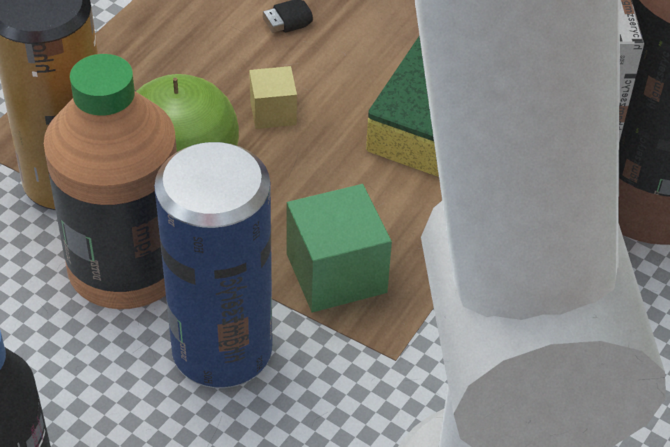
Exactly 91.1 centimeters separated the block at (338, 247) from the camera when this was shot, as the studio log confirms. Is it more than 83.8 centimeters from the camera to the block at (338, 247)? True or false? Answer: true
